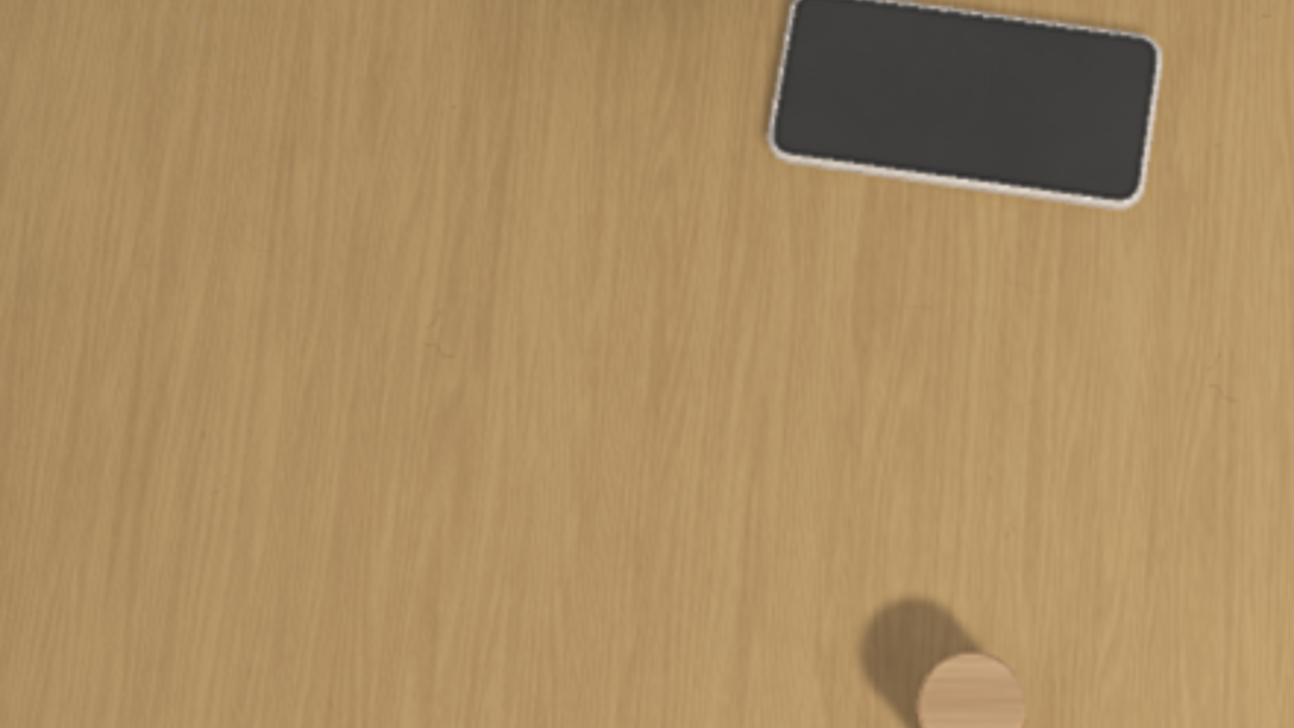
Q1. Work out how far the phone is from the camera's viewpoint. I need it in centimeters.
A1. 146 cm

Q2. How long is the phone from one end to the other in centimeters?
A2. 15 cm

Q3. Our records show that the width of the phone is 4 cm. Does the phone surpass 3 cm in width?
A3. yes

